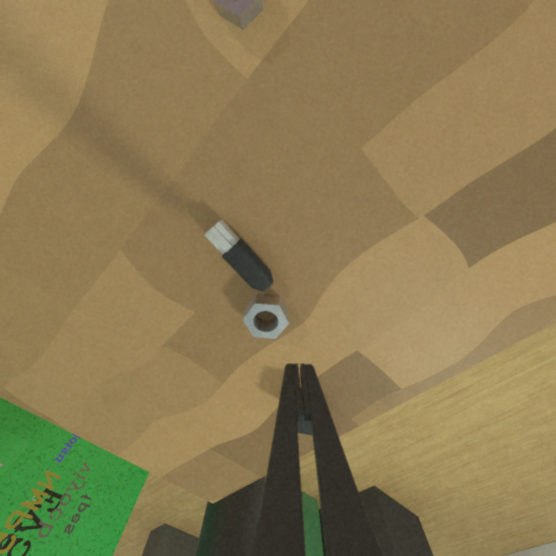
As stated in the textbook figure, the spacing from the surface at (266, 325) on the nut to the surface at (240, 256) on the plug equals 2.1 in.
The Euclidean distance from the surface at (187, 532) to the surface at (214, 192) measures 95.3 in.
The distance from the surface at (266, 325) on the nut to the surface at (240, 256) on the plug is 2.1 in.
